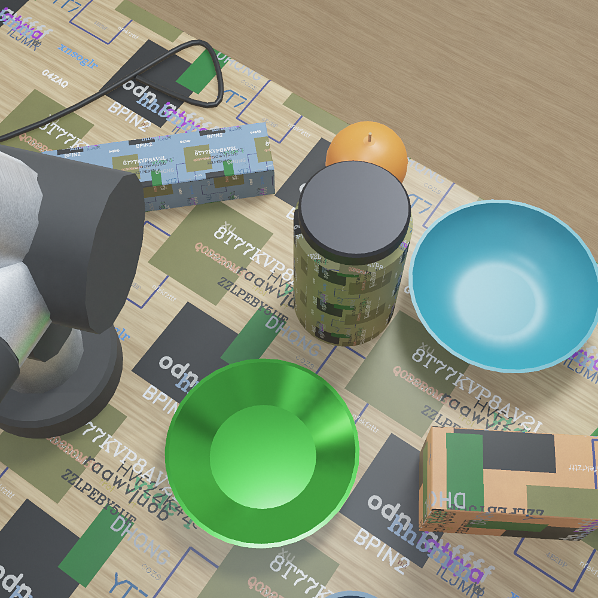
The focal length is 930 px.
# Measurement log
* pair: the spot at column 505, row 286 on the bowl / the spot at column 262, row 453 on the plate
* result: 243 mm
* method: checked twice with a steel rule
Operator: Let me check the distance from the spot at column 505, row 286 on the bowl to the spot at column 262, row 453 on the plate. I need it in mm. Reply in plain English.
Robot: Straight line: 243 mm.
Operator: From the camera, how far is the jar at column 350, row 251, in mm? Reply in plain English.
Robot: The camera is 612 mm from the jar at column 350, row 251.
